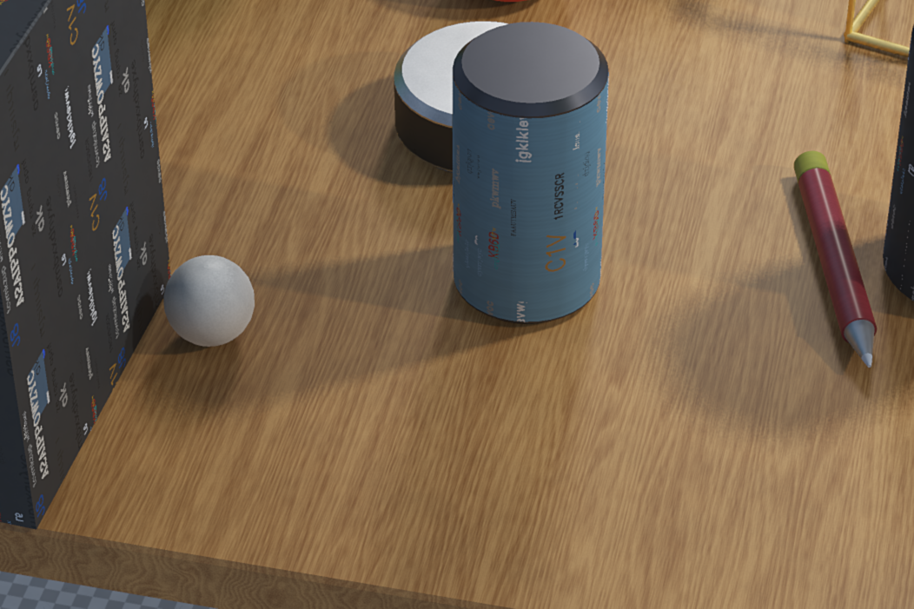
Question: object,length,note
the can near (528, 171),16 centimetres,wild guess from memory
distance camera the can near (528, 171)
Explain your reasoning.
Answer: Actual size ≈ 13.3 cm
Edge pixels: (530, 22), (530, 323)
Size in pixels = 323 − 22 = 301 px
Focal length ≈ 2720 px
Depth = focal length × actual size / size in pixels = 2720 × 13.3 / 301 = 120.2 cm
